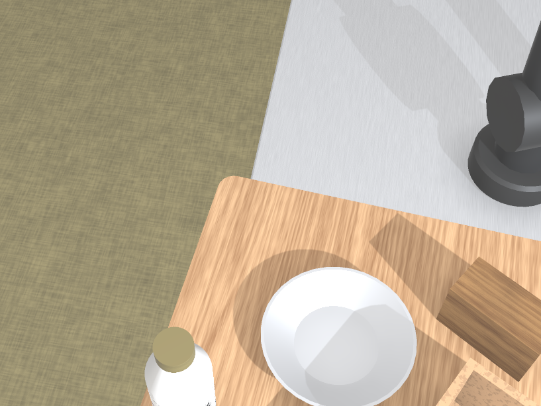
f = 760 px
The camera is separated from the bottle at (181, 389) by 22.2 inches.
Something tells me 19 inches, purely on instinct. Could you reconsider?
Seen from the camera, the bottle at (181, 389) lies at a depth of 22.2 inches.
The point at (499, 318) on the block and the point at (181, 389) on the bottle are 11.4 inches apart.
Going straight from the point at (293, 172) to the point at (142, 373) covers 34.3 inches.
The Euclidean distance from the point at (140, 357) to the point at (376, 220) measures 36.1 inches.
